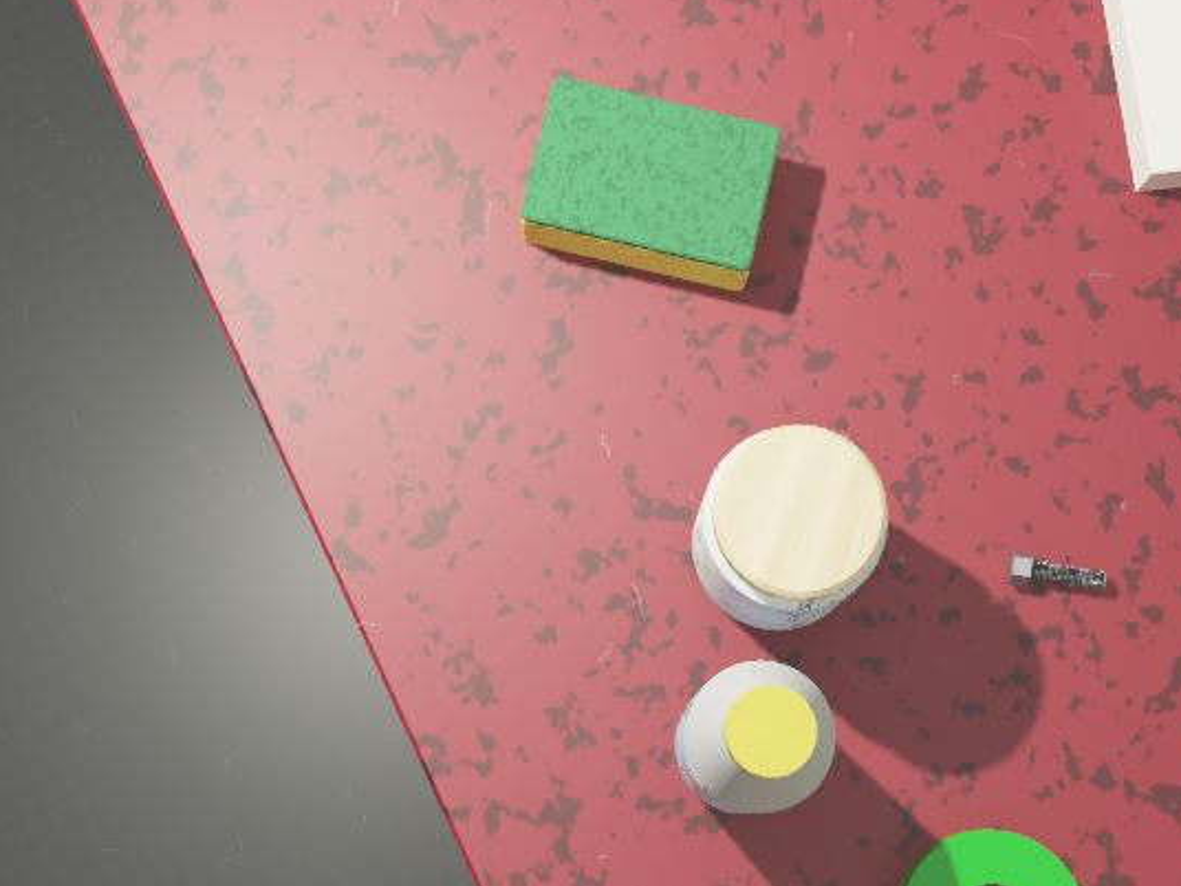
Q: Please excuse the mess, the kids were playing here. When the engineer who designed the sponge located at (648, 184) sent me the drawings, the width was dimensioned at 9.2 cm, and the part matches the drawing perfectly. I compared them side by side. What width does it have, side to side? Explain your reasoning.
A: True size ≈ 9.2 cm (given)
No estimate is needed, so the answer is 9.2 cm.
